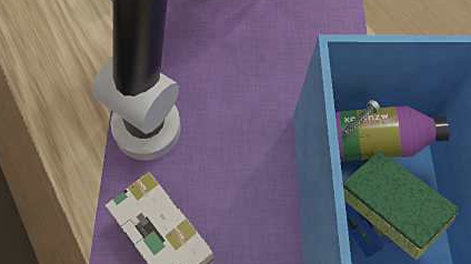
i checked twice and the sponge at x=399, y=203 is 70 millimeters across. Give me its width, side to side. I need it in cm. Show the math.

Real size = 7.0 cm (as stated)
There's nothing to calculate: the width is 7.0 cm.
